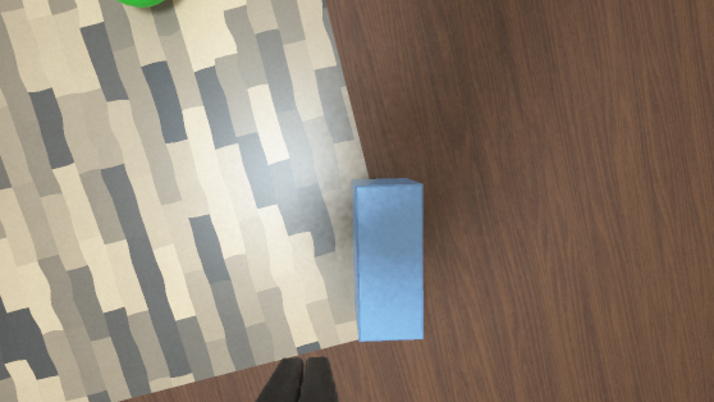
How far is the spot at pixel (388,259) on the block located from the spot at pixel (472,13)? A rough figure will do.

20 centimeters

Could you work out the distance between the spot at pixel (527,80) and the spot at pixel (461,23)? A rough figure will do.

7 centimeters

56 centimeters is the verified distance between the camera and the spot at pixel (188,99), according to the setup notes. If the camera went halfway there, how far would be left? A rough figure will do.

28 centimeters

